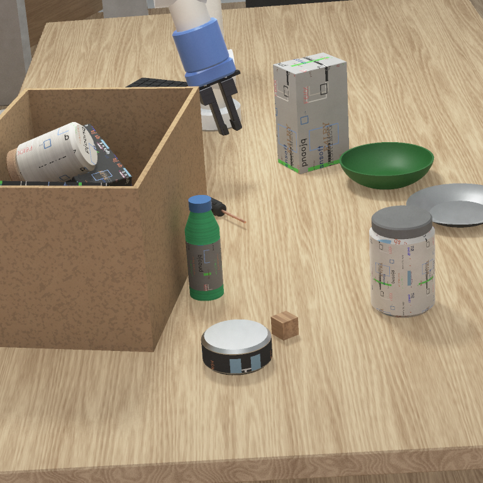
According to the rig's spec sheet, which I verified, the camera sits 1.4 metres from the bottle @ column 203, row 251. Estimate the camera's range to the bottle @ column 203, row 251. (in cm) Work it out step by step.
Distance ≈ 140.0 cm (given)
So the depth is 140.0 cm.
